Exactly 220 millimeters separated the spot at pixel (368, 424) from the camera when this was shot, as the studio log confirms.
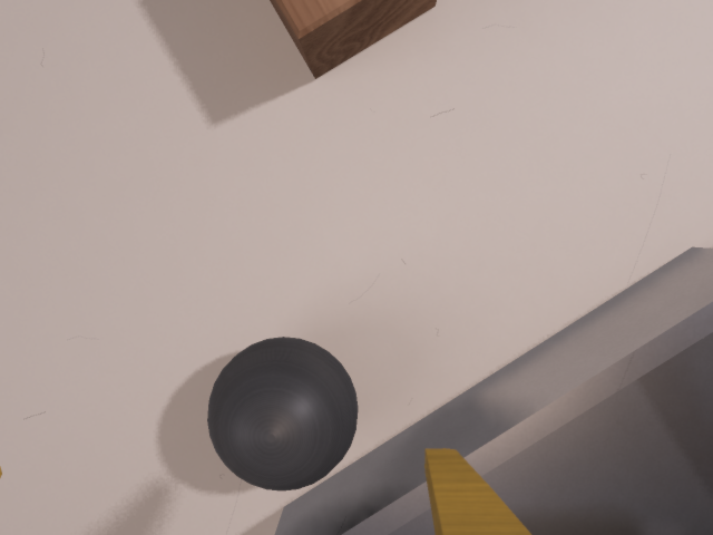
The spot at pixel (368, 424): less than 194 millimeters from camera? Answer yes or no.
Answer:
no
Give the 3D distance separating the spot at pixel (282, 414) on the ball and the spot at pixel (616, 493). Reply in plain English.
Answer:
The straight-line distance between the spot at pixel (282, 414) on the ball and the spot at pixel (616, 493) is 128 millimeters.
